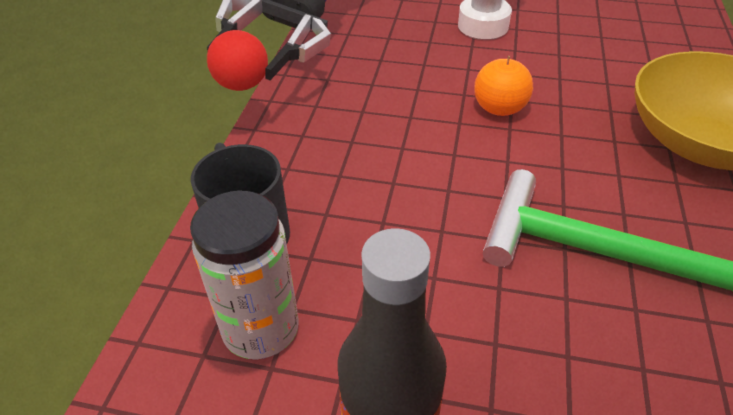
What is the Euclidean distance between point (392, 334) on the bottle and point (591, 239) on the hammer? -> roughly 13 inches
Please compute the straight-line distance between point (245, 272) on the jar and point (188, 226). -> They're about 8.4 inches apart.
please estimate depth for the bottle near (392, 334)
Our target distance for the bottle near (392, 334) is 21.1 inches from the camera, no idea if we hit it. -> The depth is 11 inches.
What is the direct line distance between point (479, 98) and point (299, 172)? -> Somewhere around 8.9 inches.
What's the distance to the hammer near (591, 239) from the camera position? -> The camera is 21.5 inches from the hammer near (591, 239).
